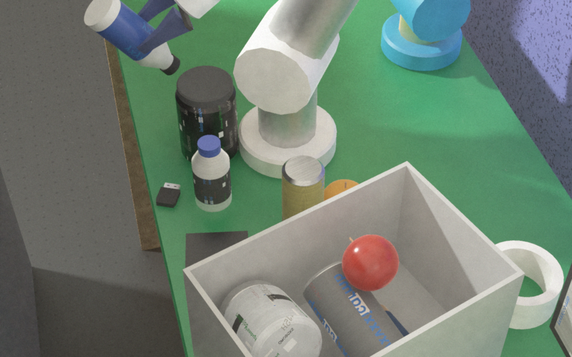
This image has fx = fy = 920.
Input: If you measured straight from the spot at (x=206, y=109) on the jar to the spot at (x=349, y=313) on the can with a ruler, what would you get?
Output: 14.9 in
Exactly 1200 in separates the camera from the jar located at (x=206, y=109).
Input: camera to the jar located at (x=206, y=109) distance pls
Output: I think there's been a mix-up: it looks like 48.7 in, not 1200 in.
